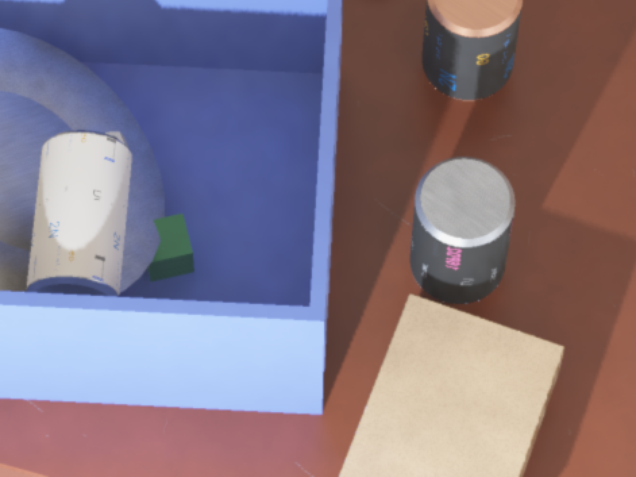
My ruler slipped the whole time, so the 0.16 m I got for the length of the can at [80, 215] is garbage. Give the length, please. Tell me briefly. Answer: 0.12 m or so.
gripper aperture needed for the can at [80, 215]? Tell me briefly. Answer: Approximately 0.06 m.
